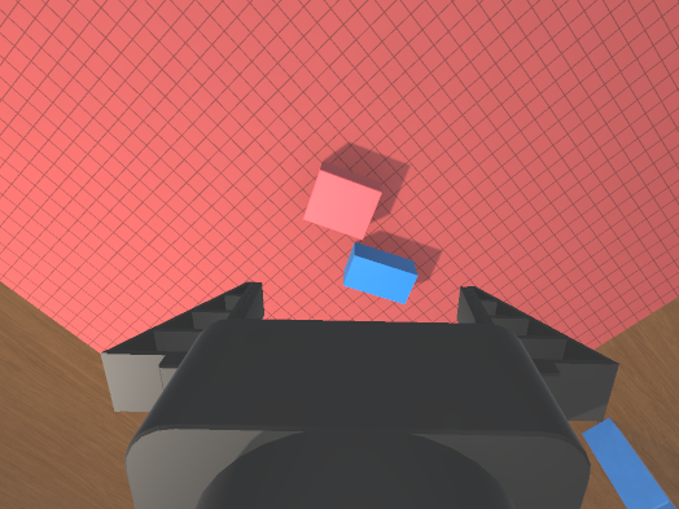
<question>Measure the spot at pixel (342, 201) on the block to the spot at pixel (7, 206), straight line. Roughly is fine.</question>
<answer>0.32 metres.</answer>
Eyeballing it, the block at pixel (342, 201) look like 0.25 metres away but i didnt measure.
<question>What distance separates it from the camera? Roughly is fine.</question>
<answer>0.37 metres.</answer>
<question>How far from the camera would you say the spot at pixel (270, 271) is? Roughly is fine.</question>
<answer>0.44 metres.</answer>
